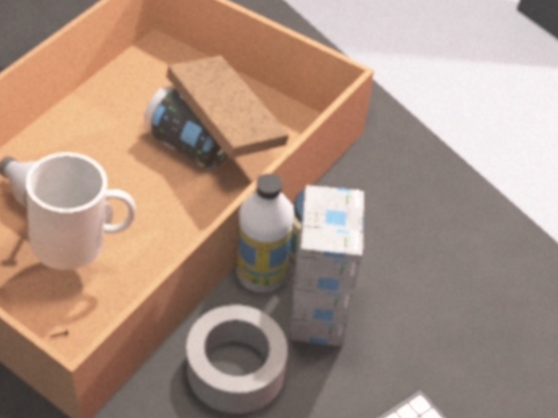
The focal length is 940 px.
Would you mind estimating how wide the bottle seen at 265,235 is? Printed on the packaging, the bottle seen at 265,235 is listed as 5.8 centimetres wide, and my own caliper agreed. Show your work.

Actual size = 5.8 cm (from the question)
Answer: 5.8 cm
